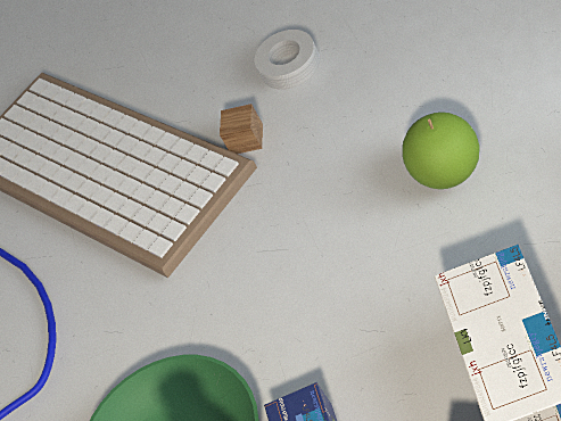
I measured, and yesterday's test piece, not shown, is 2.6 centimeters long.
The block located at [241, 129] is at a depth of 106 centimeters.
